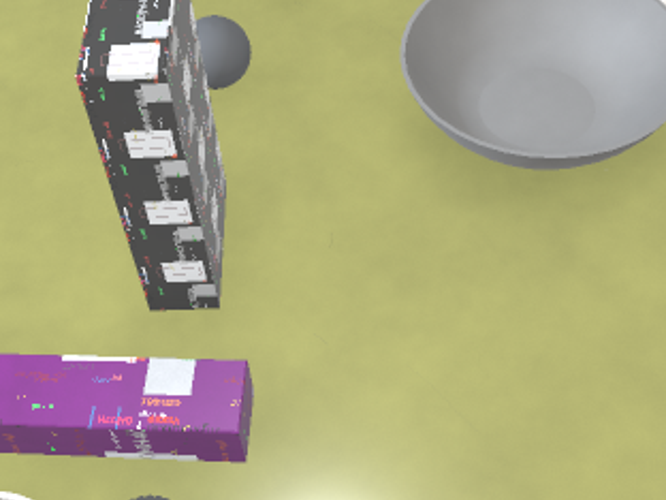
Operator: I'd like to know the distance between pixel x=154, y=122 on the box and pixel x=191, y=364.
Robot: 13.3 cm
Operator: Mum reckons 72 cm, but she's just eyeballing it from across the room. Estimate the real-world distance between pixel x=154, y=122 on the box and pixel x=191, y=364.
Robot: 13.3 cm
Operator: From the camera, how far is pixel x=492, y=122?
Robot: 69.3 cm
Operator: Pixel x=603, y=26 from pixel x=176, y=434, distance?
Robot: 38.1 cm
